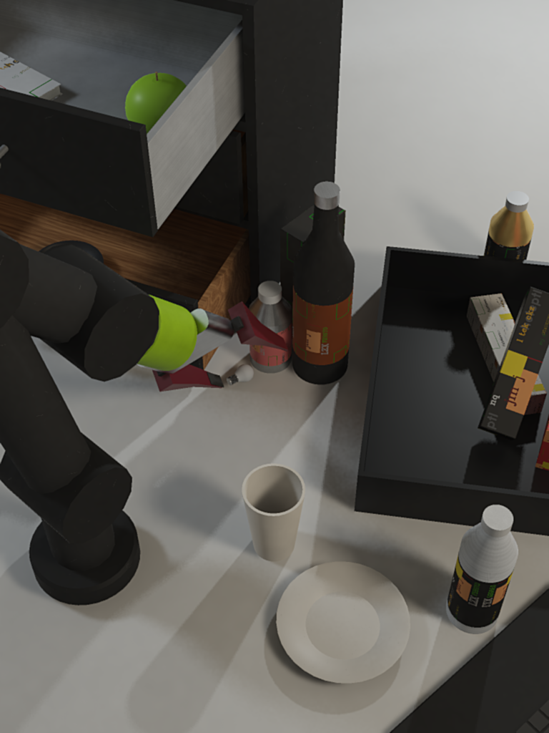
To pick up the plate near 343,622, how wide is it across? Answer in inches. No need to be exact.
About 6 inches
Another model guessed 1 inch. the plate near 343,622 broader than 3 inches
Yep
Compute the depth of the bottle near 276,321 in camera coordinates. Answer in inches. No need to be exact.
About 53 inches
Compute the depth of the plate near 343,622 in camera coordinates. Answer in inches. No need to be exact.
About 46 inches
